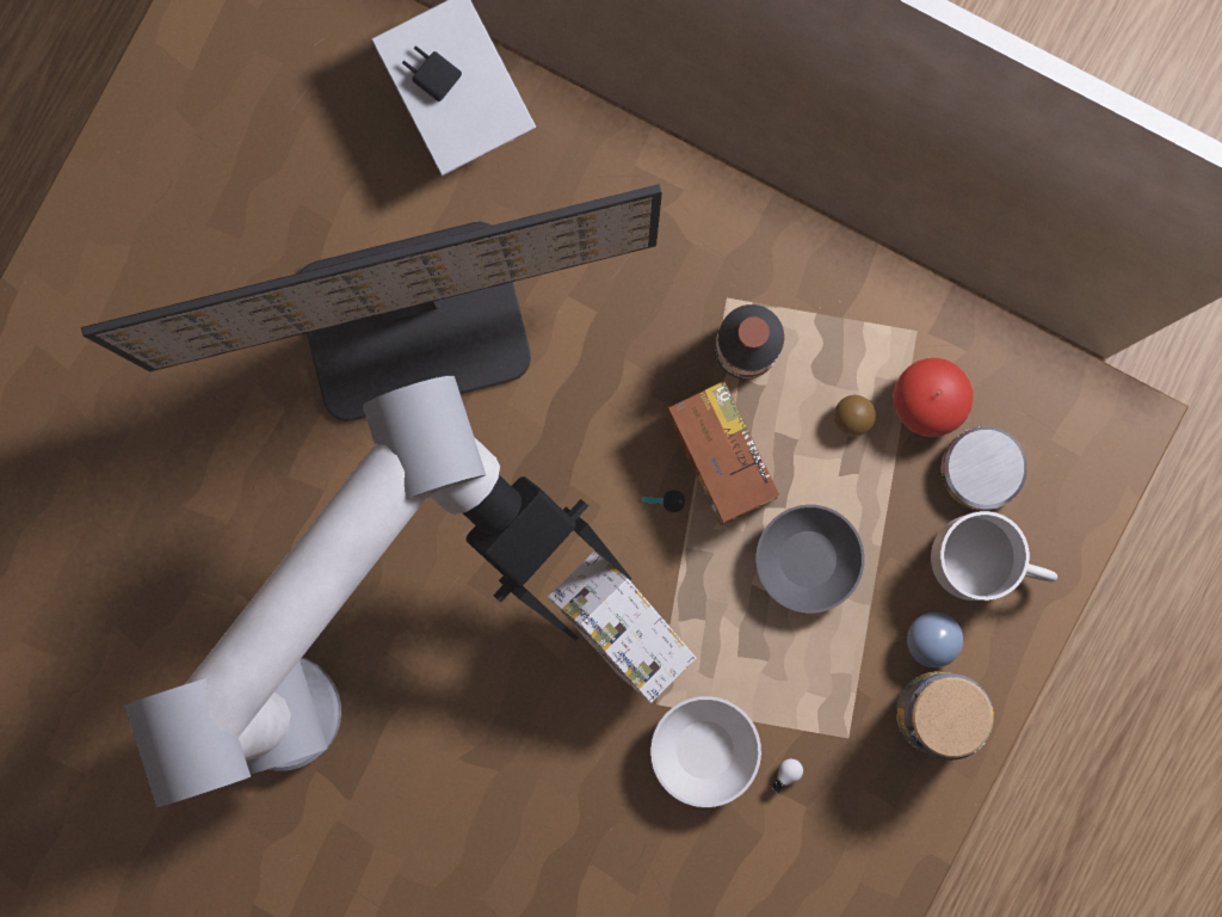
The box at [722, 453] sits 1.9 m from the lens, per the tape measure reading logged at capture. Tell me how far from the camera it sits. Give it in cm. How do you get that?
Distance from the camera = 190.0 cm (as stated)
There's nothing to calculate: the depth is 190.0 cm.
